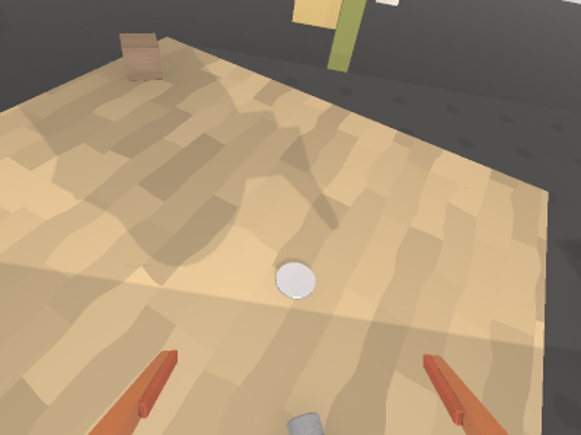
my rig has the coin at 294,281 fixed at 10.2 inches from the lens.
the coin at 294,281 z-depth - 10.2 inches
